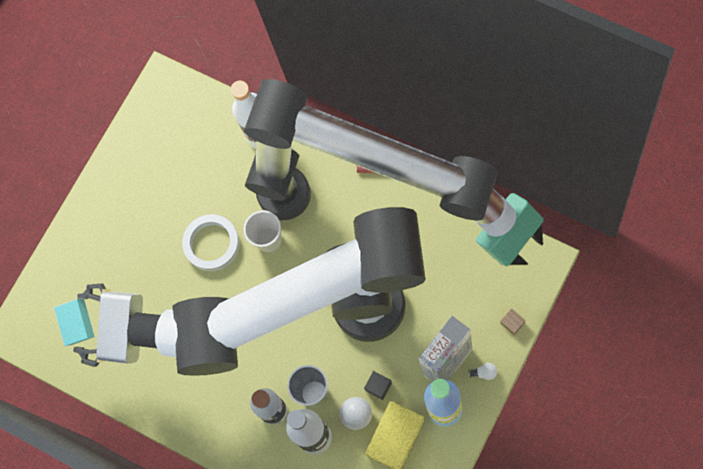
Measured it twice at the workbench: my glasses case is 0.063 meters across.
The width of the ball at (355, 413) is 0.05 meters.
